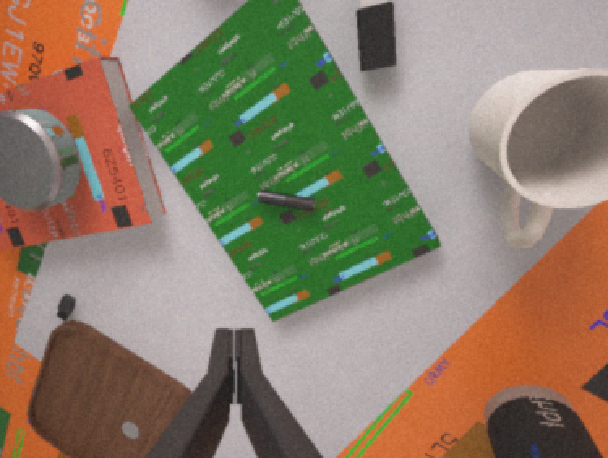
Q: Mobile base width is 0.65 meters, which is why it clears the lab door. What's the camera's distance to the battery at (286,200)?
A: The distance from the camera to the battery at (286,200) is 0.342 meters.
